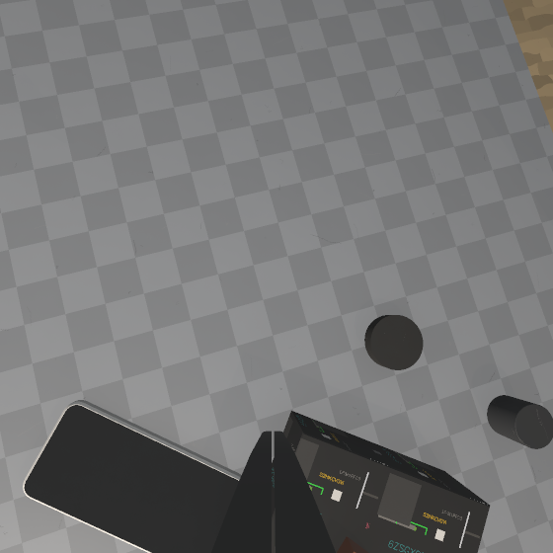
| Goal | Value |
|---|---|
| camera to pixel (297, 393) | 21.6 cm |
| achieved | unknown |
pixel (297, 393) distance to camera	26.4 cm
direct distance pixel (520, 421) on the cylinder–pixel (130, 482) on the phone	29.2 cm
